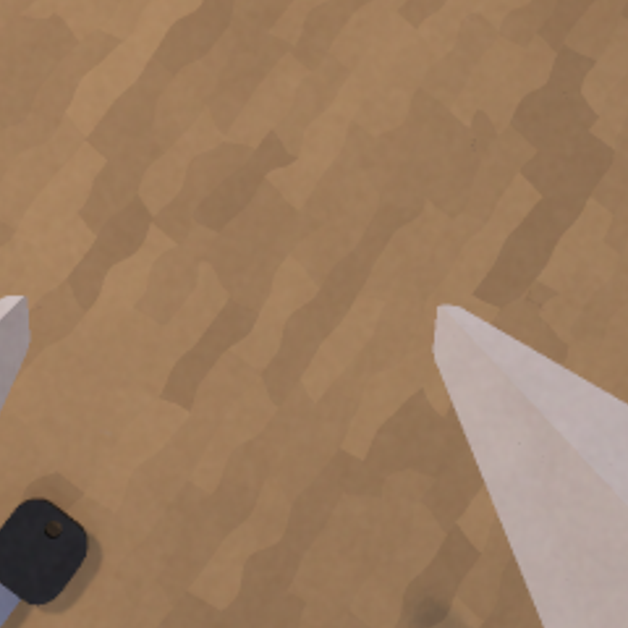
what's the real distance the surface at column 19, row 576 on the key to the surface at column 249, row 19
150 mm

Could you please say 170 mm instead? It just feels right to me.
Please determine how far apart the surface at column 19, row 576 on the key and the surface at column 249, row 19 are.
150 mm

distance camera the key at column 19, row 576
181 mm

